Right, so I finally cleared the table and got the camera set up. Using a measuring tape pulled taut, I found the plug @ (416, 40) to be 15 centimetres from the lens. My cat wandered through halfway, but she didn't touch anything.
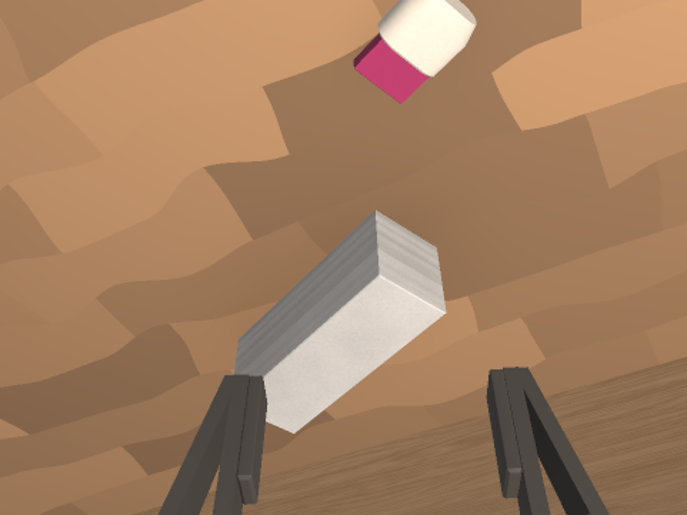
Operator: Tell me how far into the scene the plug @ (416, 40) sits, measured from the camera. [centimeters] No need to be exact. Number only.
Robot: 15
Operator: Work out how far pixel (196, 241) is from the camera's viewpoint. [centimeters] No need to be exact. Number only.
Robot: 20
